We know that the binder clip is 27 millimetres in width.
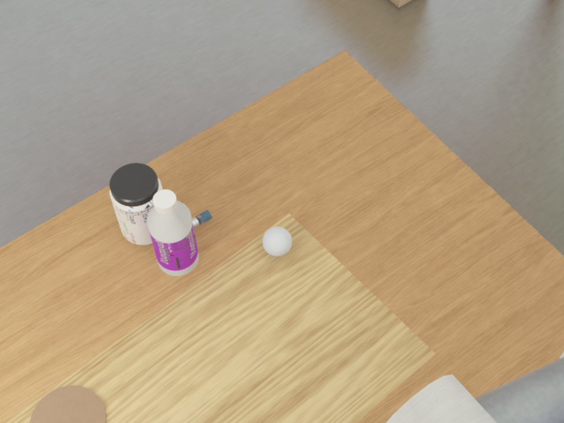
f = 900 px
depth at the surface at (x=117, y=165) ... 2413 millimetres
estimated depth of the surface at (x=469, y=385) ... 1177 millimetres
